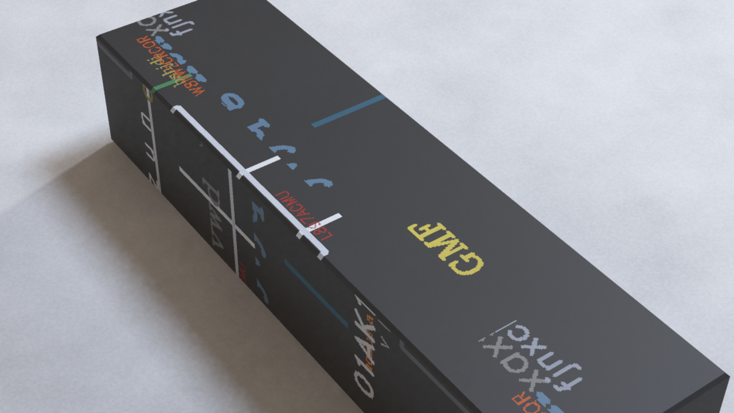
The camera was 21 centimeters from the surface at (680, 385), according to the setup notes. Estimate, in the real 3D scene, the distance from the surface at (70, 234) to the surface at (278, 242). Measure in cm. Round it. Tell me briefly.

6 centimeters

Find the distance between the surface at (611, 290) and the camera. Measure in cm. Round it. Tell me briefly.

23 centimeters from the camera.

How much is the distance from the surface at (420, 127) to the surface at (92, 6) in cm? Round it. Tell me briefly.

It comes to 13 centimeters.

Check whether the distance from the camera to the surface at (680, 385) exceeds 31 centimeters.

nope

